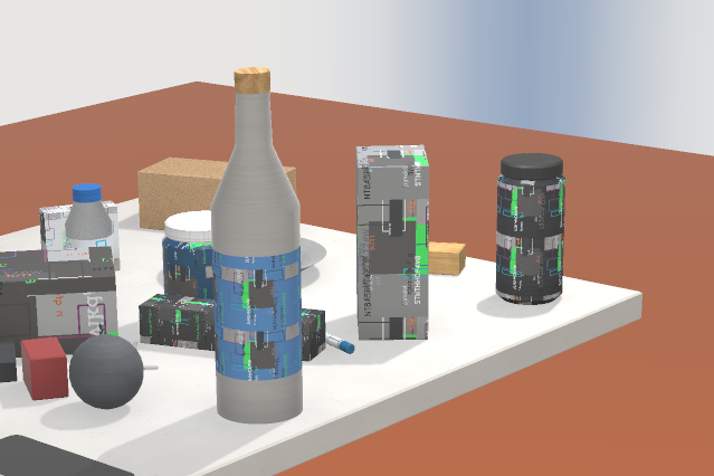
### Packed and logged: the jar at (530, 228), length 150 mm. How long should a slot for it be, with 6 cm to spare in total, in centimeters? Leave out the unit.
21

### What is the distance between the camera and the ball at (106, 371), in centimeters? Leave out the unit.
174

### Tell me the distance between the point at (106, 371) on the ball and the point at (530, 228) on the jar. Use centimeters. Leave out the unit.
50

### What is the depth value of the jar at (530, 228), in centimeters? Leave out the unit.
199

